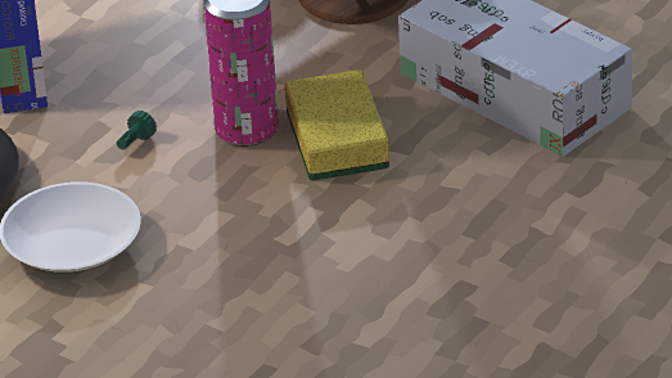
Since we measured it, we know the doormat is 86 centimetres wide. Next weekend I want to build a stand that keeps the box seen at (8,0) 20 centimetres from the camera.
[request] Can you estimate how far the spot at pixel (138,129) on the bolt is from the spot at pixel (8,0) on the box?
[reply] ~15 centimetres
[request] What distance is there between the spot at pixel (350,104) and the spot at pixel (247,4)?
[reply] ~13 centimetres
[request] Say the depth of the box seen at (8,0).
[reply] ~256 centimetres
